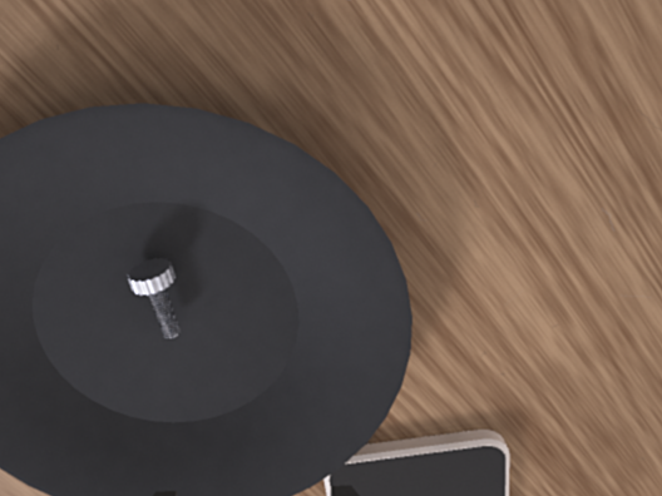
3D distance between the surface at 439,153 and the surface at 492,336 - 8 centimetres
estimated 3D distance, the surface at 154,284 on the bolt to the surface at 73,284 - 3 centimetres
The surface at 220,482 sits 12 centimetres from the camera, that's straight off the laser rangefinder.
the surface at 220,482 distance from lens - 12 centimetres
